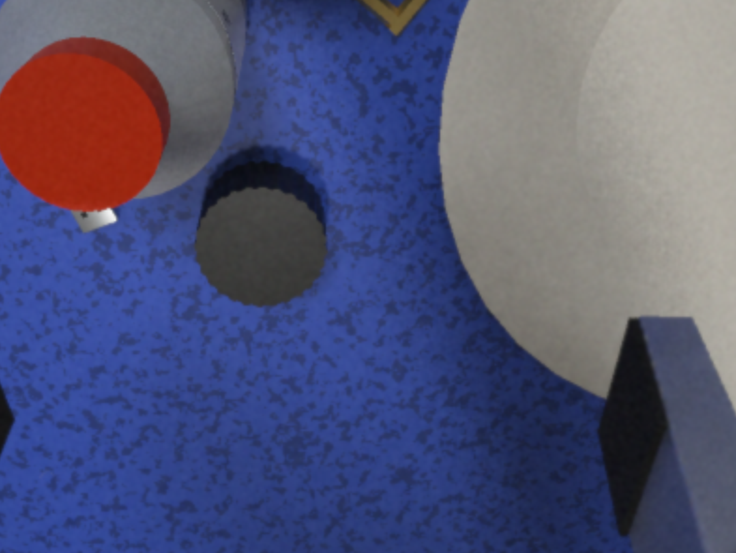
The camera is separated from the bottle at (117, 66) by 6.3 inches.
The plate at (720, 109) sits 11.2 inches from the camera.
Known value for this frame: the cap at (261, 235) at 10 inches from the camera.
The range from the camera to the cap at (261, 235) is 10 inches.
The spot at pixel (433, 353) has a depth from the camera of 11.9 inches.
